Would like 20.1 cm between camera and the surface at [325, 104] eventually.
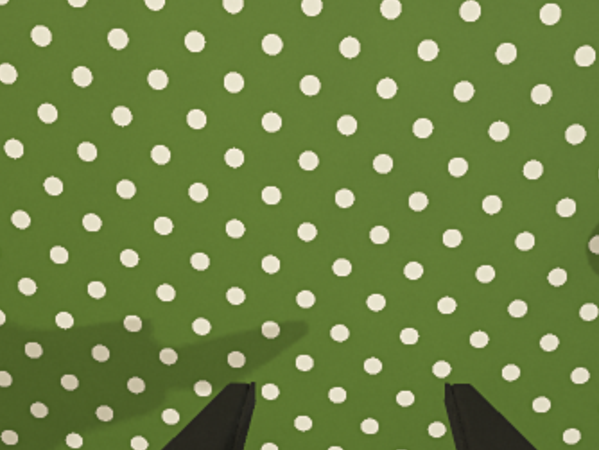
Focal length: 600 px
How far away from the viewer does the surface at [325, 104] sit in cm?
18.2 cm
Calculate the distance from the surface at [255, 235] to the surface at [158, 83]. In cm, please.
5.6 cm
